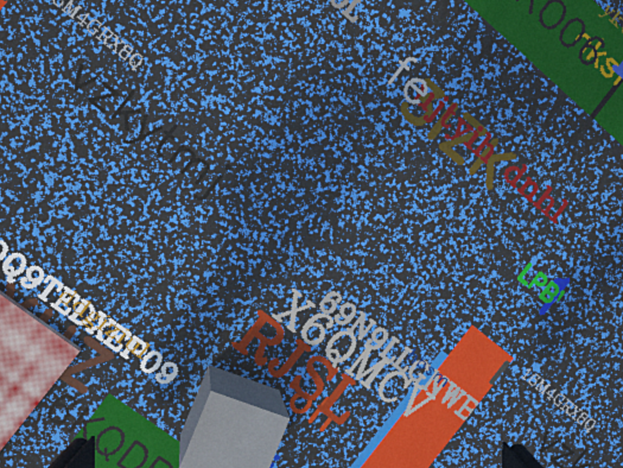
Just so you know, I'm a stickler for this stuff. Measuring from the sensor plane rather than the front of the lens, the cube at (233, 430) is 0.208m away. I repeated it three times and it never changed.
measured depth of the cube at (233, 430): 0.208m
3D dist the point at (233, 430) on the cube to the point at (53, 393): 0.065m
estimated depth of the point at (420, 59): 0.233m
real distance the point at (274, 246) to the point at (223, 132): 0.043m
